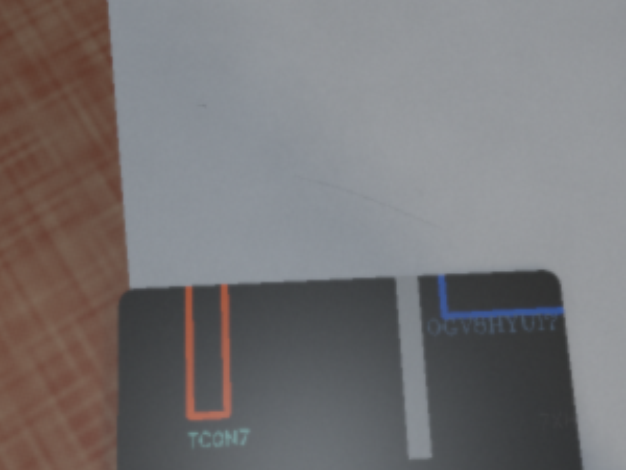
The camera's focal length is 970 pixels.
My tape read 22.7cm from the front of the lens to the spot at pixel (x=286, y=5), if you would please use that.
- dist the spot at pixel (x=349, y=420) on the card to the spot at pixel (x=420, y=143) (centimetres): 6.4
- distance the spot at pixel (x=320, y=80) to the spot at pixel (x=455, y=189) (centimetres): 4
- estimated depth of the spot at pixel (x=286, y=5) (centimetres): 22.7
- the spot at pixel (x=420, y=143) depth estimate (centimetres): 21.8
